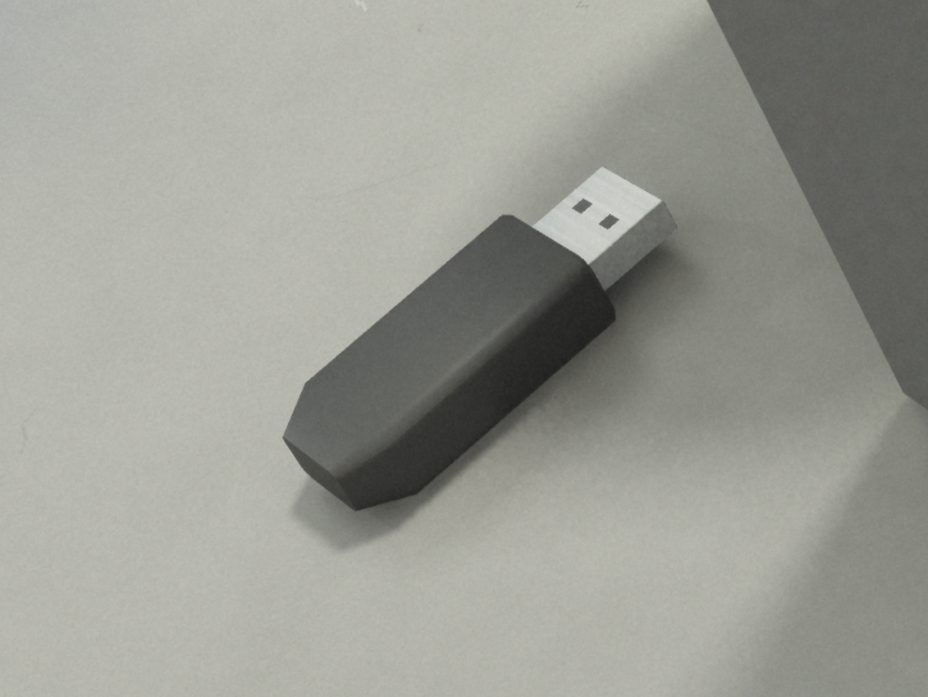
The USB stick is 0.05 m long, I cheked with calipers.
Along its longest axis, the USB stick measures 0.05 m.
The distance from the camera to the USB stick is 0.39 m.
